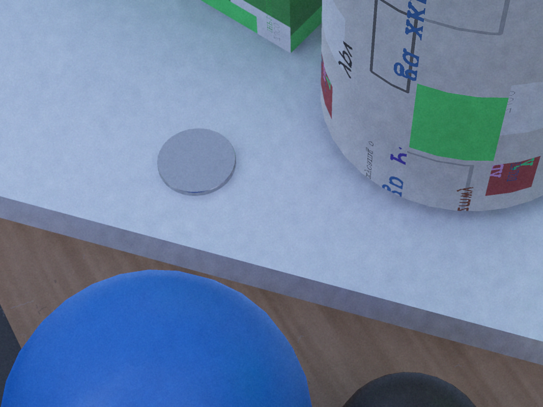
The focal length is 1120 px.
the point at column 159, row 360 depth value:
232 millimetres.
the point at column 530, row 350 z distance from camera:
303 millimetres.
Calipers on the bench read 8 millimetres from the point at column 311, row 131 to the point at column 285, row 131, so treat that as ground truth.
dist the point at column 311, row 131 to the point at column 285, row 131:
8 millimetres.
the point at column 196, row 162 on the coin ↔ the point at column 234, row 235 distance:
28 millimetres.
